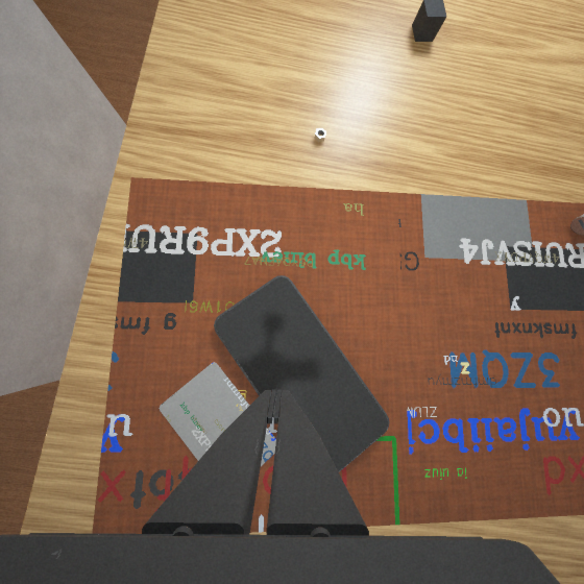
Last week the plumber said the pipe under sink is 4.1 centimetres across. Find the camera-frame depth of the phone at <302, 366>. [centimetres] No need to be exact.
Around 18 centimetres
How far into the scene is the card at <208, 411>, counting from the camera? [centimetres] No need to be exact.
Around 18 centimetres
